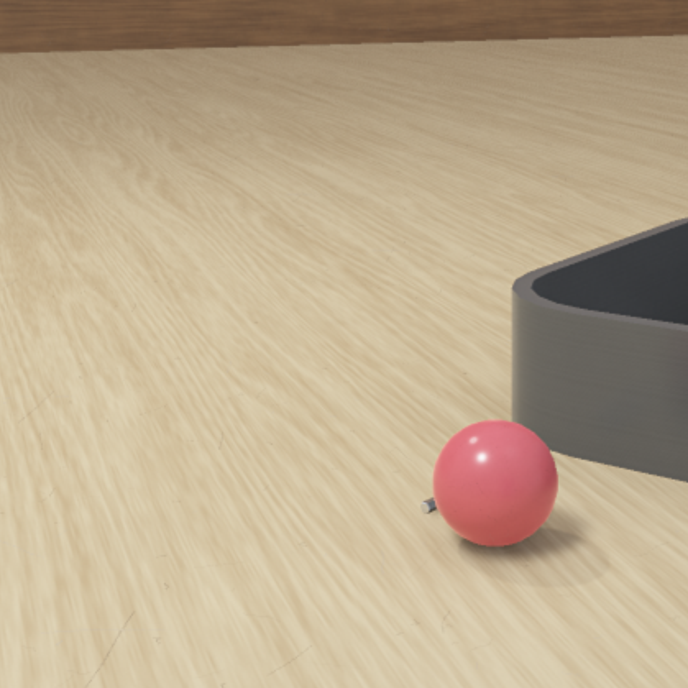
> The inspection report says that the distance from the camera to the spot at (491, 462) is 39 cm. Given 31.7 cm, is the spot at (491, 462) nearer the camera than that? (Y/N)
N
